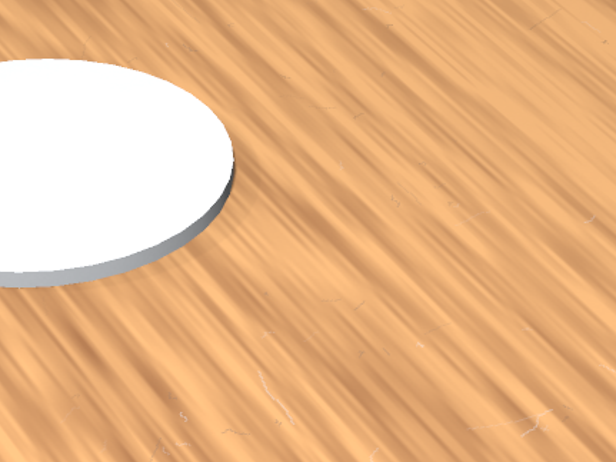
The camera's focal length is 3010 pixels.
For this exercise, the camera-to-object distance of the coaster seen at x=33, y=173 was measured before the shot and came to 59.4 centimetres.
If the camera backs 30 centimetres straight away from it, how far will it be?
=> 89.4 centimetres
